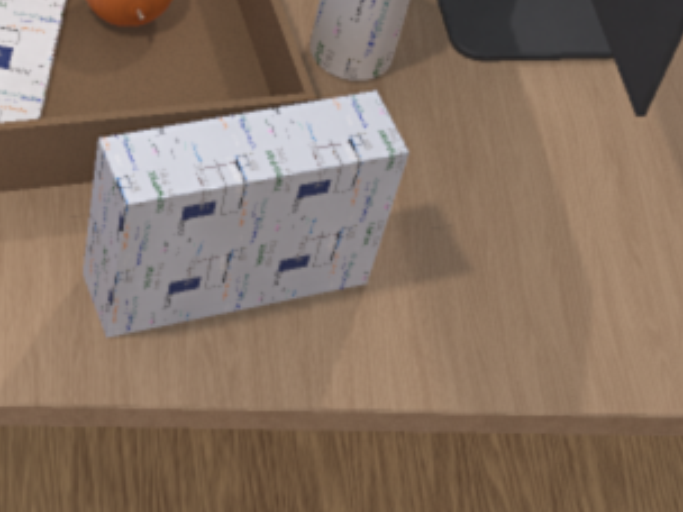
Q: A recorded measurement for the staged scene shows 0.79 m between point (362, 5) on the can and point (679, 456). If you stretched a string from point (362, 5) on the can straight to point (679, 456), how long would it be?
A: 0.79 m
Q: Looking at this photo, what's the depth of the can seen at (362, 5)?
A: 1.11 m
